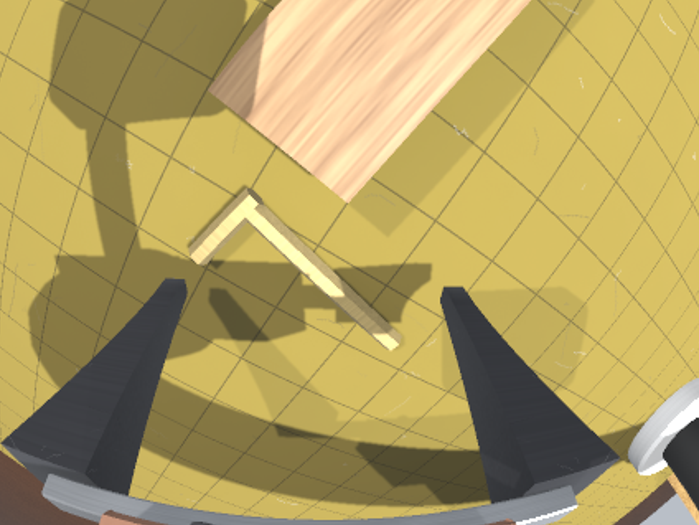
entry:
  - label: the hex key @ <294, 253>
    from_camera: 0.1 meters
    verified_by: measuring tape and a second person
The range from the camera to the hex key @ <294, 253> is 0.1 meters.
